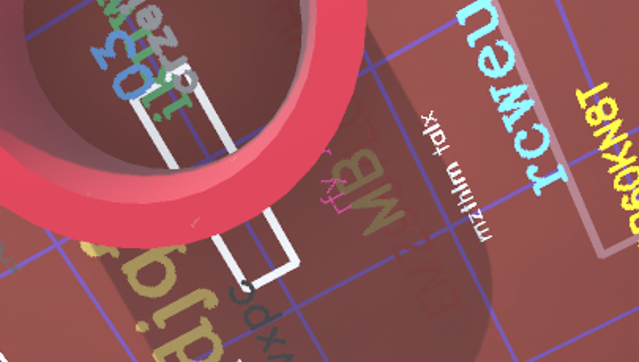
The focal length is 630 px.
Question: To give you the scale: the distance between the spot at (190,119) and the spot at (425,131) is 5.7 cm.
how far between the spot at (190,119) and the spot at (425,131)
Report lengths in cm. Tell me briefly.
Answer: 5.7 cm, as you mentioned.

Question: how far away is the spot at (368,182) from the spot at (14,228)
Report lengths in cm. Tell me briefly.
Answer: Straight line: 8.9 cm.

